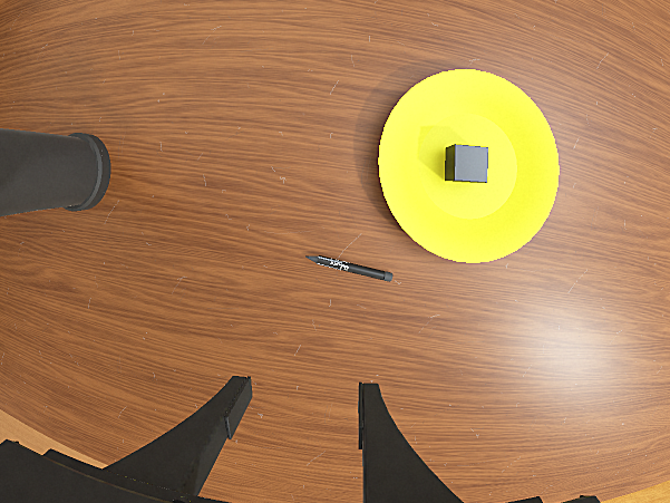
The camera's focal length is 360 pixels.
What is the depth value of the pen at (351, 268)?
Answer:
About 0.343 meters from the camera.
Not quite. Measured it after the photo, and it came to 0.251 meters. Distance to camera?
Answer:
Based on your figure, 0.251 meters.
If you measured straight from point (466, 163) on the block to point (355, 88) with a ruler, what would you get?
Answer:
Straight line: 0.093 meters.
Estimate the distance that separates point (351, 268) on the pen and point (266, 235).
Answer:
0.065 meters
